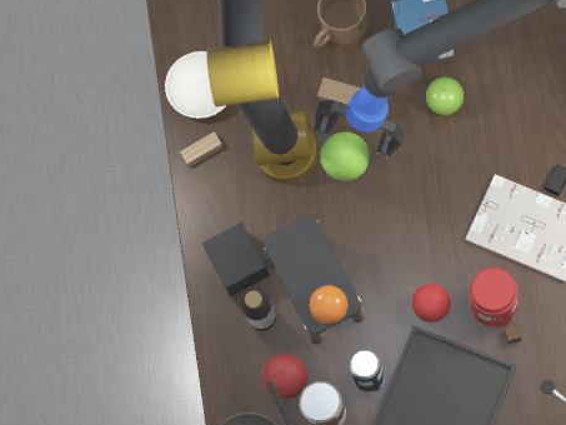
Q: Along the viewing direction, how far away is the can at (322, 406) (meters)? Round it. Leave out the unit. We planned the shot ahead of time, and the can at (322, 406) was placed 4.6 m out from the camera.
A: 4.6
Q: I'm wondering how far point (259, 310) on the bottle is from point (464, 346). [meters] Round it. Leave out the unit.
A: 0.5
